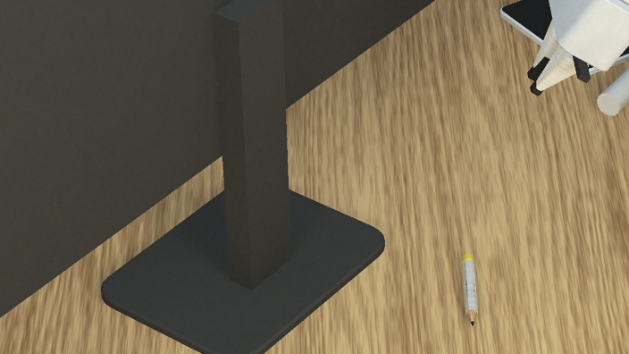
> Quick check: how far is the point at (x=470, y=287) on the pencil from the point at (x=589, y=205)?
17 centimeters
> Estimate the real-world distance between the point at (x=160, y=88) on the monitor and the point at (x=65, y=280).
27 centimeters
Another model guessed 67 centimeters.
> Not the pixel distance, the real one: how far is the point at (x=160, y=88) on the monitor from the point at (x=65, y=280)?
27 centimeters
